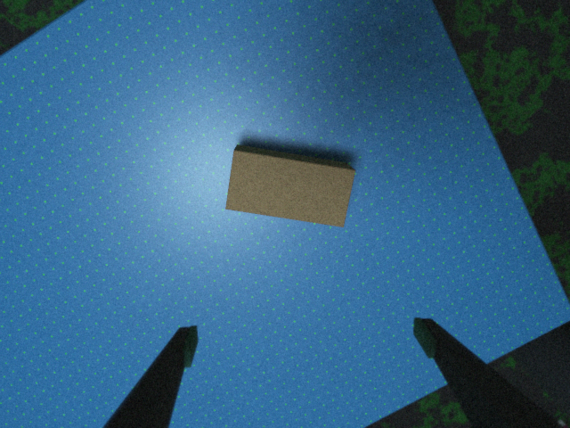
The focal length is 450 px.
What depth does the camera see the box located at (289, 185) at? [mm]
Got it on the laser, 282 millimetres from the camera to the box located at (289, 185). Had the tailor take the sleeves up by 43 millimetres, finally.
282 millimetres

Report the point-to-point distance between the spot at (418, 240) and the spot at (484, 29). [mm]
About 686 millimetres

